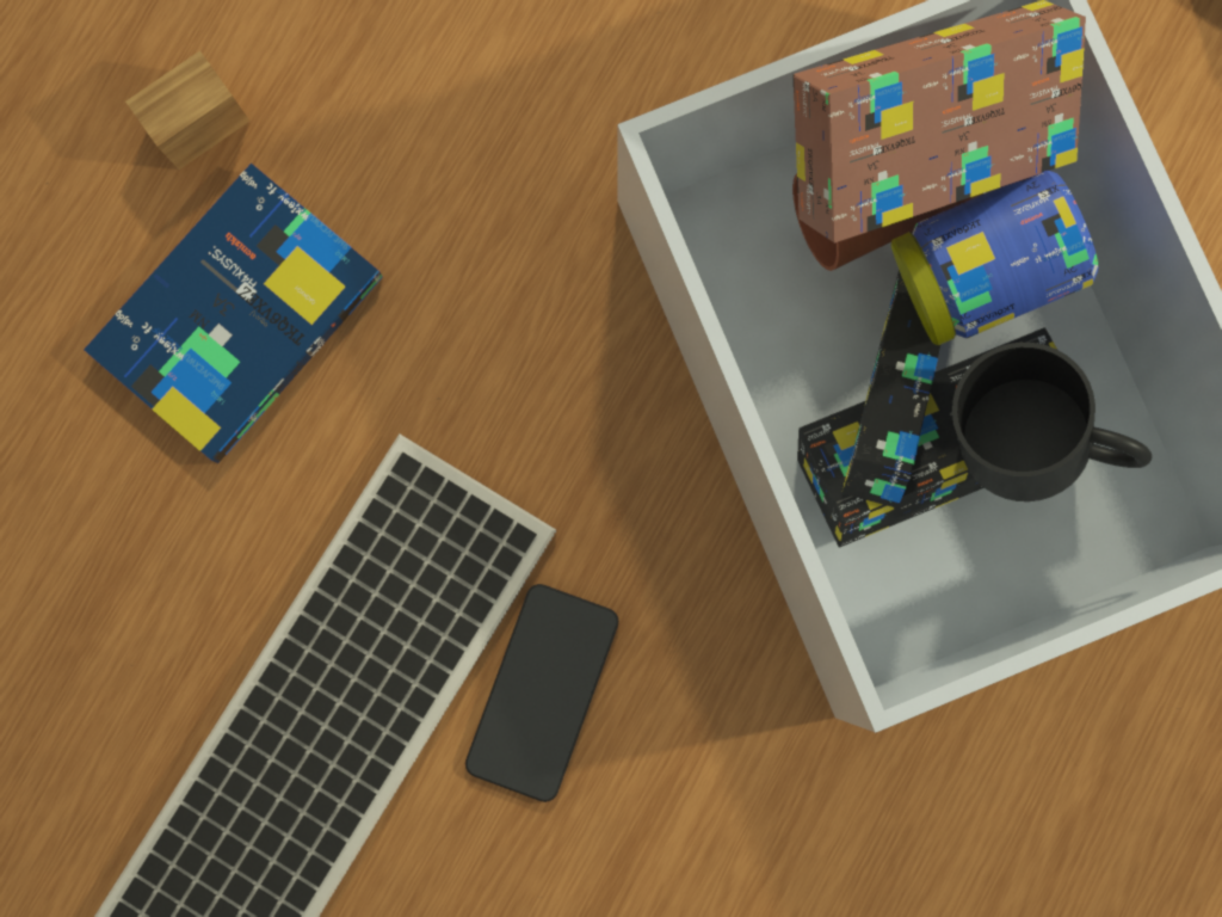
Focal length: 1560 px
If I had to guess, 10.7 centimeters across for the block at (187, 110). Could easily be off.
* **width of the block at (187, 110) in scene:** 6.2 centimeters.
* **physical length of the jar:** 11.3 centimeters.
